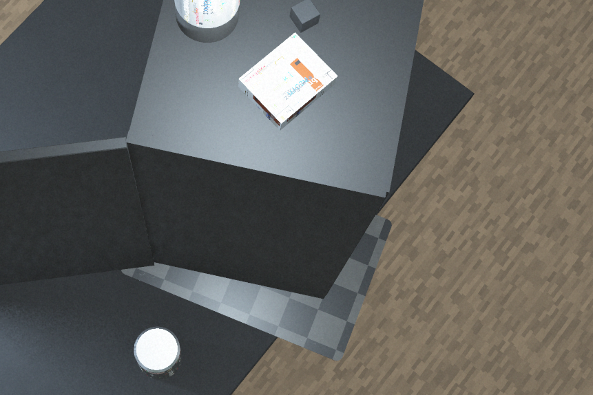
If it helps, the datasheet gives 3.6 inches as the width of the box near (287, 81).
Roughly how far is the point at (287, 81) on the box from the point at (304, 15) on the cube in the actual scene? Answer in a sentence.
From the point at (287, 81) on the box to the point at (304, 15) on the cube it is 3.4 inches.

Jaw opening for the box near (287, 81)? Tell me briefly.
The width of the box near (287, 81) is 3.6 inches.

